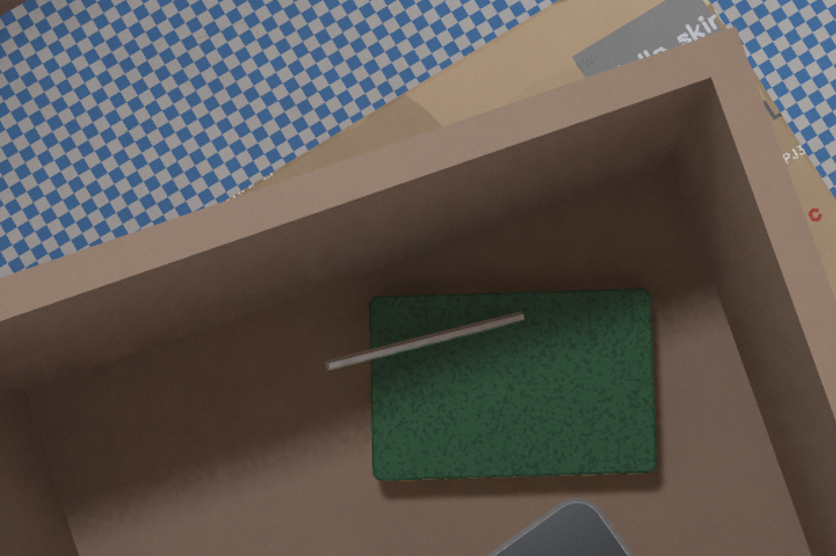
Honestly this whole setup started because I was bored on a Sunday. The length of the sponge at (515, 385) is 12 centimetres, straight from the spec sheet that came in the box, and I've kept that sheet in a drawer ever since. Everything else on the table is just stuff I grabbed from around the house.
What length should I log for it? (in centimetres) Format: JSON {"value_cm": 12}
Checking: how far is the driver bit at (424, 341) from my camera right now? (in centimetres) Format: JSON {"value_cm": 103.4}
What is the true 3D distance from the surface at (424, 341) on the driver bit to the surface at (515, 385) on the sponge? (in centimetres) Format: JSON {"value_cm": 4.7}
